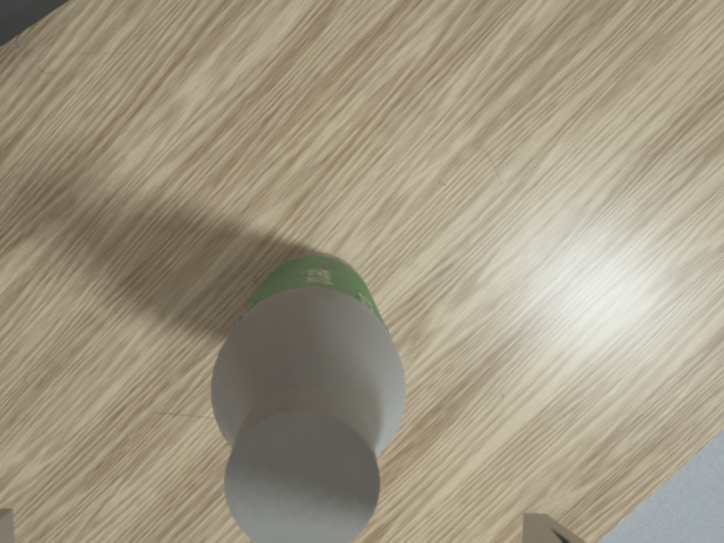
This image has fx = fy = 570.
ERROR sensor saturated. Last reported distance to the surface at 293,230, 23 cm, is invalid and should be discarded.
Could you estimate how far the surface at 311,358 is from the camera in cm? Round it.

13

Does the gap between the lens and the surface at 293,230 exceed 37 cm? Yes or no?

no

